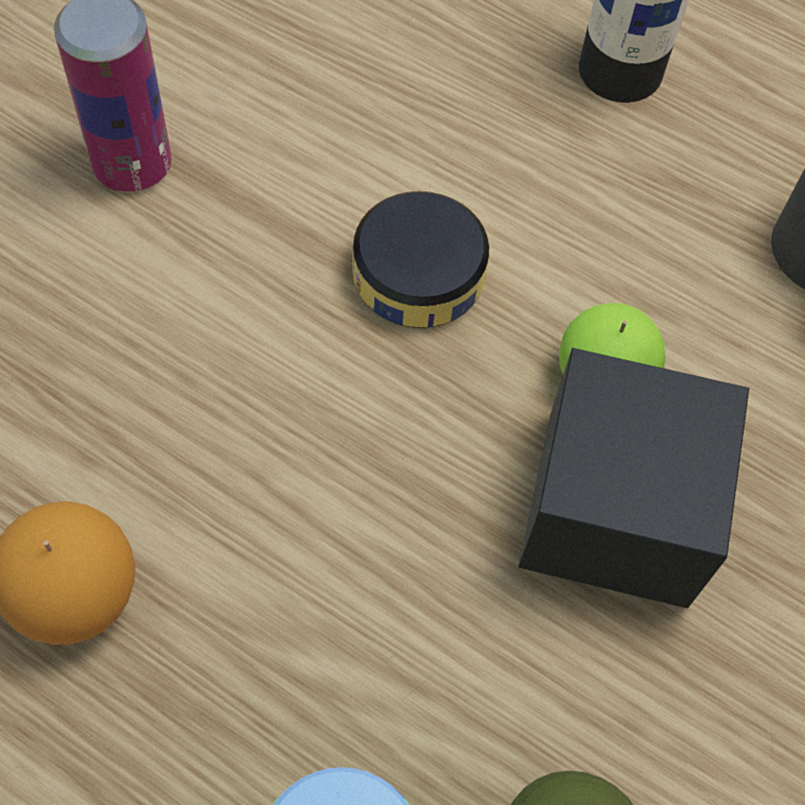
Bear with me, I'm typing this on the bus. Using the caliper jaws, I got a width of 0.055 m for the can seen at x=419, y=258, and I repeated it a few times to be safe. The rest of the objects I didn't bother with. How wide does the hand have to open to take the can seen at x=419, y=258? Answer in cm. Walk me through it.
True size = 5.5 cm, as given
So the width is 5.5 cm.
